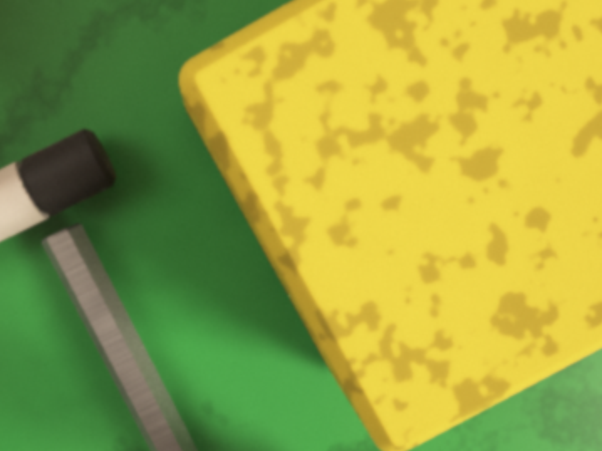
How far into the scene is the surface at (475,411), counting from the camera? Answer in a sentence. The depth at the surface at (475,411) is 9.5 cm.
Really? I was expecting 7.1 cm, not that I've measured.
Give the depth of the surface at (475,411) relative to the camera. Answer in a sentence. In camera coordinates, the surface at (475,411) has a depth of 9.5 cm.
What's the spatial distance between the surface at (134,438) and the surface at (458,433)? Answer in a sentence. Going straight from the surface at (134,438) to the surface at (458,433) covers 6.2 cm.
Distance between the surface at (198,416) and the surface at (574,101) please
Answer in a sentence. In the real scene, the surface at (198,416) and the surface at (574,101) are separated by 8.2 cm, point to point.
